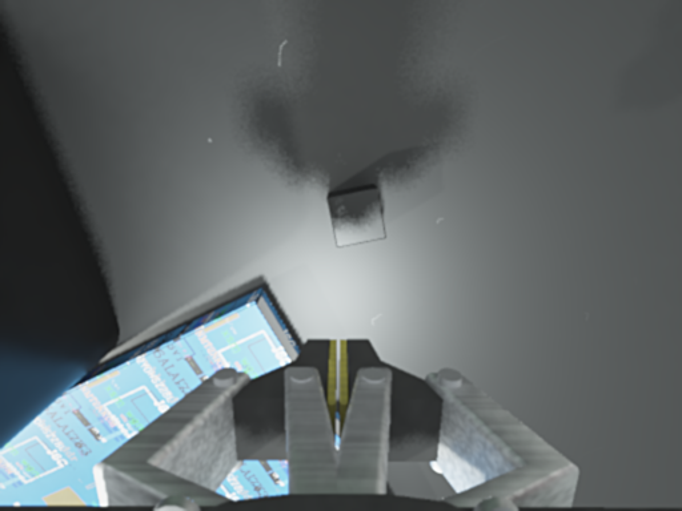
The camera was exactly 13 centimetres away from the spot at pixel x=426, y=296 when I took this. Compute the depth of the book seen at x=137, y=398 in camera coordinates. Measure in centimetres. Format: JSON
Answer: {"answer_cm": 13}
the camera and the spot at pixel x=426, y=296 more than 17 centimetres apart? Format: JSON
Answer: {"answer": false}
